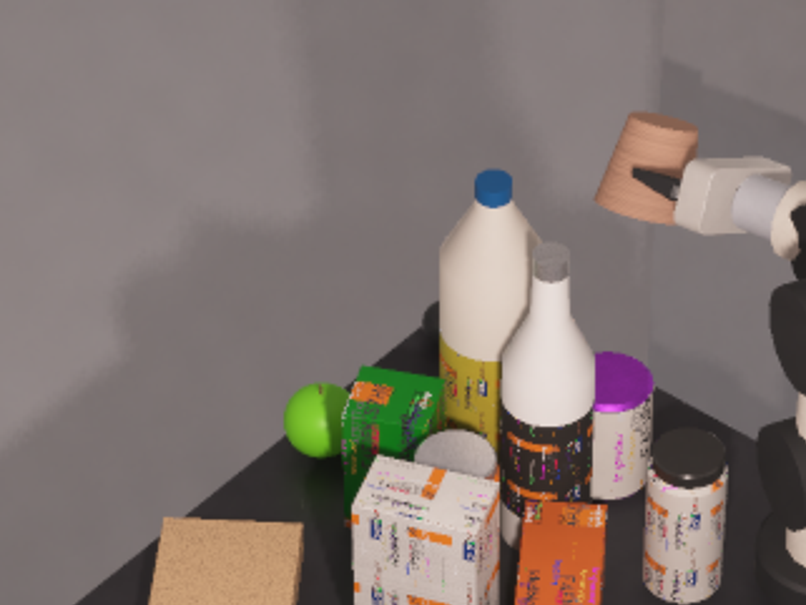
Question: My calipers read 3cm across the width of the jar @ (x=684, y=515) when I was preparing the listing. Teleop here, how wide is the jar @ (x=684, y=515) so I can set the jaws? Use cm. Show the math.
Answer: Physical span = 3.0 cm (your figure)
Answer: 3.0 cm
